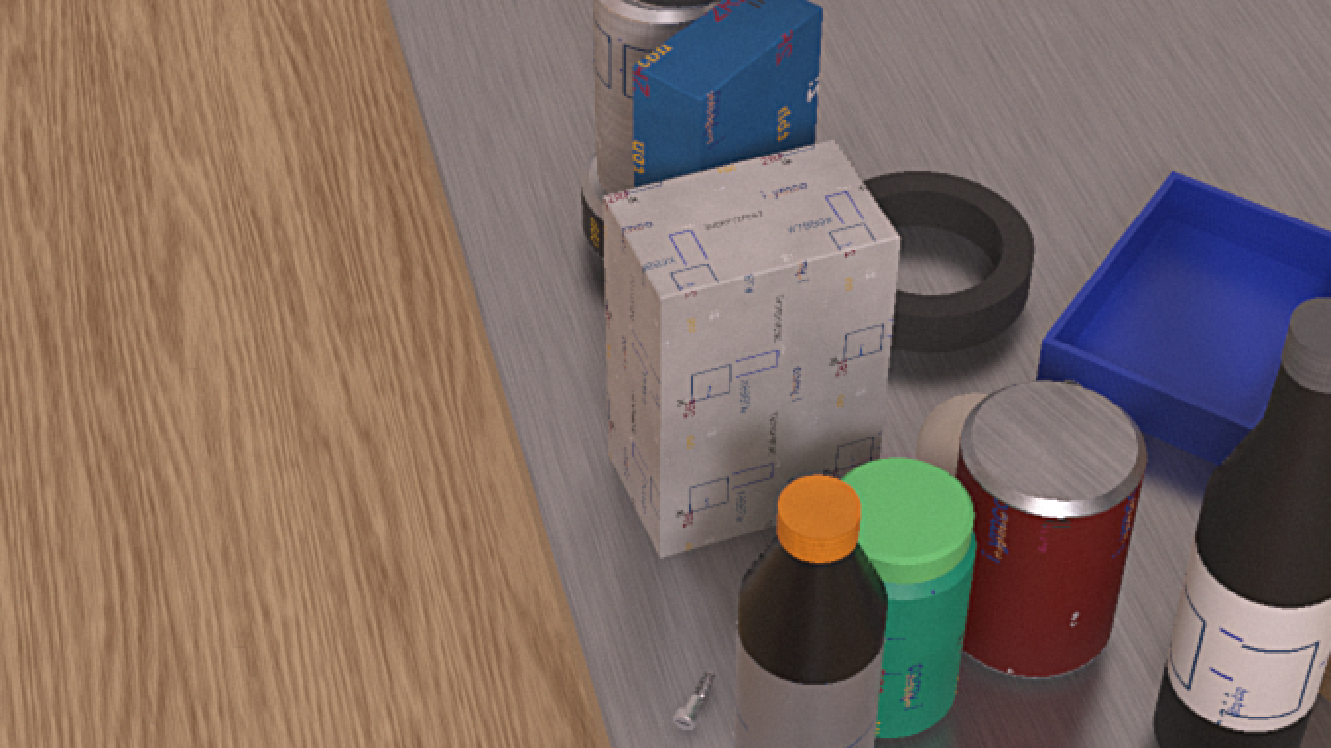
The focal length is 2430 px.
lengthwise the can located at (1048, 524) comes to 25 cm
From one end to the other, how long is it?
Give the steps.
True size ≈ 25.0 cm (as stated)
Answer: 25.0 cm
